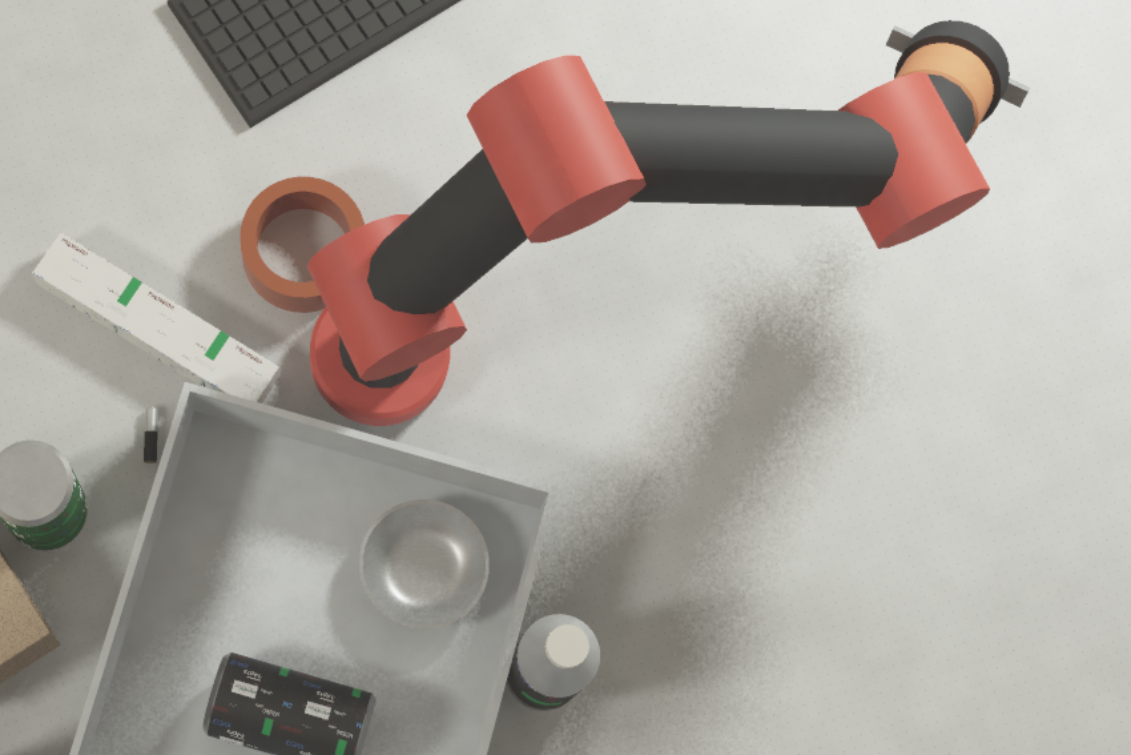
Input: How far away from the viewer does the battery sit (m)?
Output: 1.88 m
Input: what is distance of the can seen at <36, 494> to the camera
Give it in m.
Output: 1.76 m
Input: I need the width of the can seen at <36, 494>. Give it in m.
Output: 0.06 m
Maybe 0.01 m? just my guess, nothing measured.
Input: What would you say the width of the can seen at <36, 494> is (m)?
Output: 0.06 m
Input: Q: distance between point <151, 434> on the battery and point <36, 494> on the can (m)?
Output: 0.15 m
